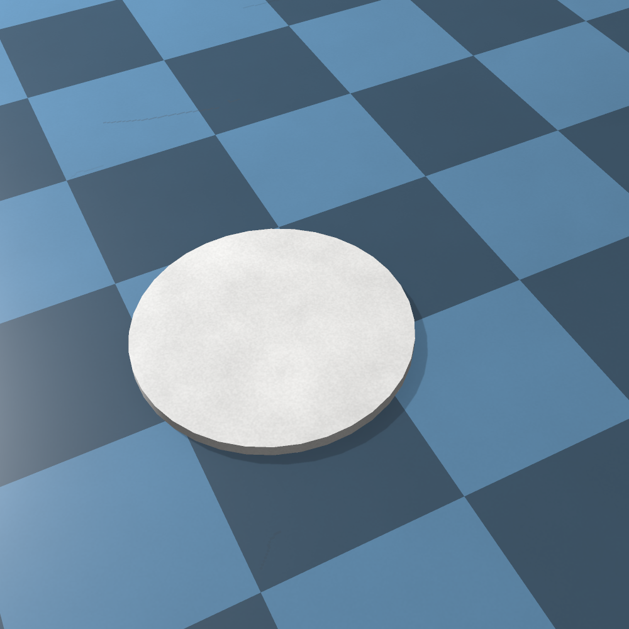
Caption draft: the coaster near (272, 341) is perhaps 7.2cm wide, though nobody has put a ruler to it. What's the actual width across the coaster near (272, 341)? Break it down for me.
Distance ≈ 26.4 cm
Edges: (129, 342), (414, 342)
Apparent size = 414 - 129 = 285 px
Focal length ≈ 870 px
Physical size = distance × apparent size / focal length = 26.4 × 285 / 870 = 8.6 cm
